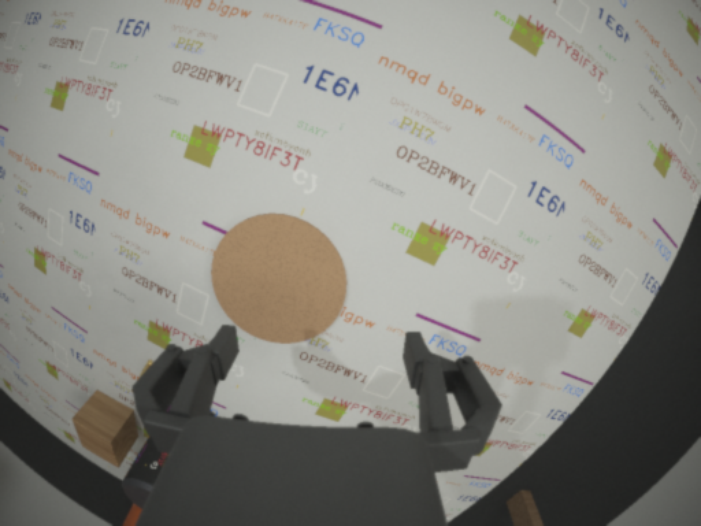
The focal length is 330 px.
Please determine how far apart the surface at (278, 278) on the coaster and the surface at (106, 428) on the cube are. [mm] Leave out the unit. 272
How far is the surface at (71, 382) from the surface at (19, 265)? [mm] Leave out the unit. 161
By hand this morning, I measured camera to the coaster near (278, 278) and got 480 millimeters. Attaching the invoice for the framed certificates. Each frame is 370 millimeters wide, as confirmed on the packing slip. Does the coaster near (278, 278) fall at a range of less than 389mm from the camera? no
